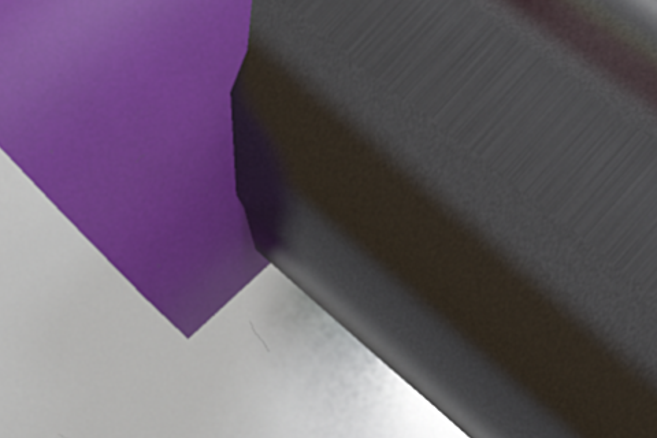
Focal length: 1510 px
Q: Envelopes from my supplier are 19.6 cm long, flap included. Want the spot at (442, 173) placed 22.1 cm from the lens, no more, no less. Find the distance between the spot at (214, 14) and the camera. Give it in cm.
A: 20 cm
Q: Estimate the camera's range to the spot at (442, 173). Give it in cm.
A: 18.7 cm
